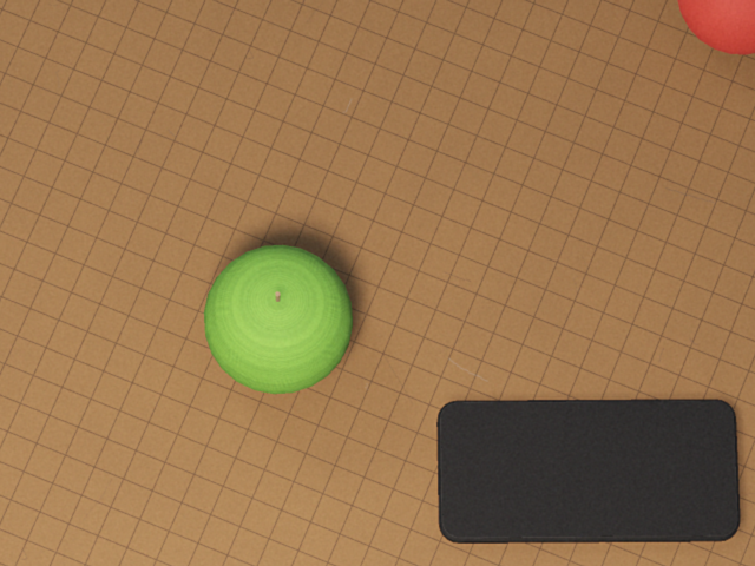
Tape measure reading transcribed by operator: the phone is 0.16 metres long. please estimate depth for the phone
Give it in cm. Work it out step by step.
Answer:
Real span = 16.0 cm (from the question)
Edges: (438, 472), (738, 470)
Apparent span = sqrt((738 - 438)^2 + (472 - 470)^2) = 300 px
Focal length: about 3150 px
Depth = focal length * real span / apparent span = 3150 * 16.0 / 300 = 168.0 cm
